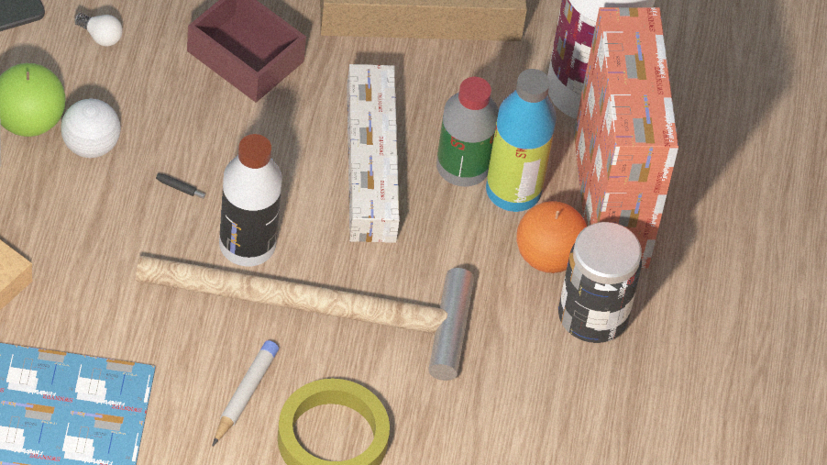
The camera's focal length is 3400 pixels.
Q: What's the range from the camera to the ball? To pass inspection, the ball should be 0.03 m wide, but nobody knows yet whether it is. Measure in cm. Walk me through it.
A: Physical size ≈ 5.5 cm
Edge pixels: (61, 128), (119, 128)
Size in the image = 119 − 61 = 58 px
Depth = focal length × physical size / size in the image = 3400 × 5.5 / 58 = 322.4 cm
